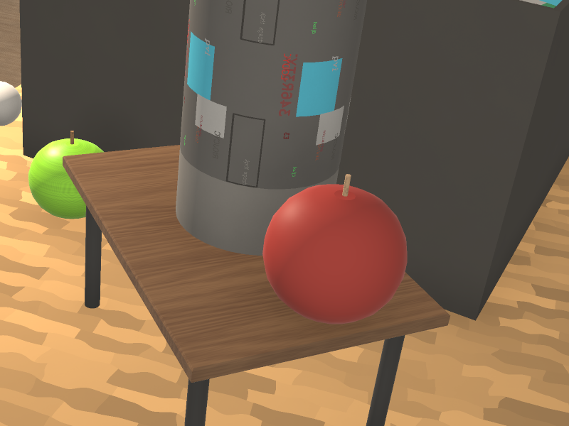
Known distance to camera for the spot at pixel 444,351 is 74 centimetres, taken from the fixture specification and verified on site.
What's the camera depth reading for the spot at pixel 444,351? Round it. 74 centimetres
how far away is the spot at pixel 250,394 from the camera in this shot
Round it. 66 centimetres
